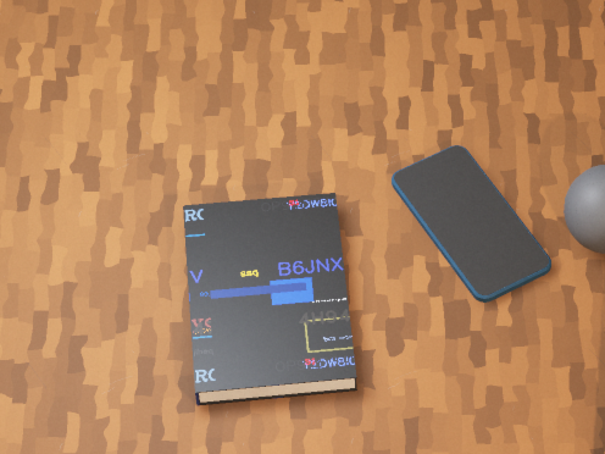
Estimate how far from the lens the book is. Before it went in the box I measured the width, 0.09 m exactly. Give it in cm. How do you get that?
Actual size ≈ 9.0 cm, as given
Endpoints: (189, 305), (345, 291)
Apparent size = √((345 − 189)² + (305 − 291)²) = 157 px
Focal length ≈ 2210 px
Depth = focal length × actual size / apparent size = 2210 × 9.0 / 157 = 126.7 cm
